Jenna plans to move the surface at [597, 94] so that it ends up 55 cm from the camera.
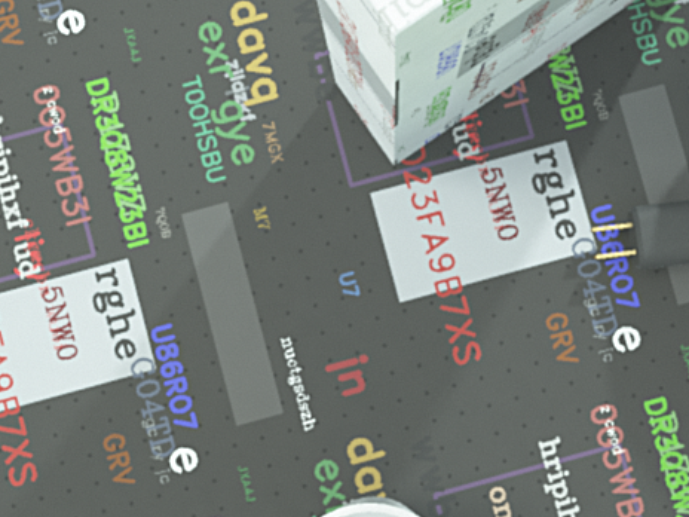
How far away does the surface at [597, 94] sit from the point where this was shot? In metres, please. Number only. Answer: 0.622
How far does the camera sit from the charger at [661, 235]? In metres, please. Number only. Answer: 0.596
